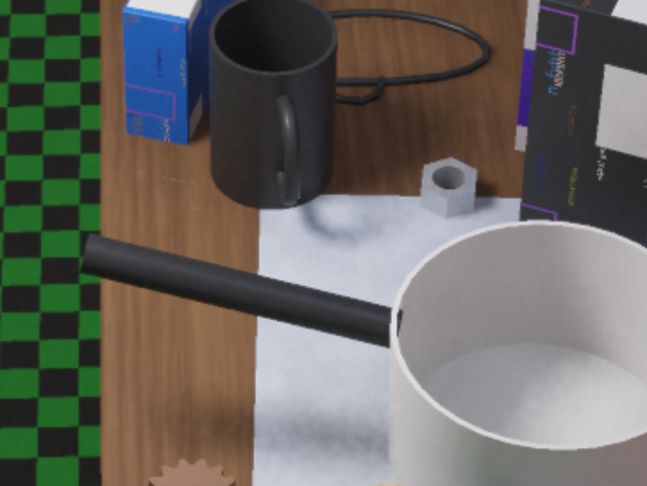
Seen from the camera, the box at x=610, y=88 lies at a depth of 5.3 ft.
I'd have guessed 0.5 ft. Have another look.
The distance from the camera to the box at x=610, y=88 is 5.3 ft.
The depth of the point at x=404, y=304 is 5.1 ft.
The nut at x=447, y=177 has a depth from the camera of 5.8 ft.
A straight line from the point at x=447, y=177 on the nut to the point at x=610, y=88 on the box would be 0.6 ft long.
